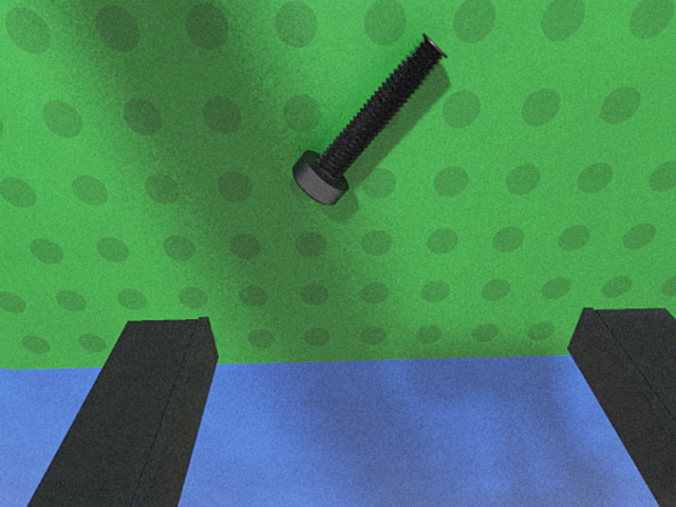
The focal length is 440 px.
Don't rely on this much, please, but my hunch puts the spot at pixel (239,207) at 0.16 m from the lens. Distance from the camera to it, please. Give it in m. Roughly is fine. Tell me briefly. Its depth is about 0.2 m.
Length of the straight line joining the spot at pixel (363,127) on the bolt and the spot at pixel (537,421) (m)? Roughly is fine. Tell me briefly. I get 0.25 m.
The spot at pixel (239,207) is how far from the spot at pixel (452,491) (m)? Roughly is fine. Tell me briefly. About 0.29 m.
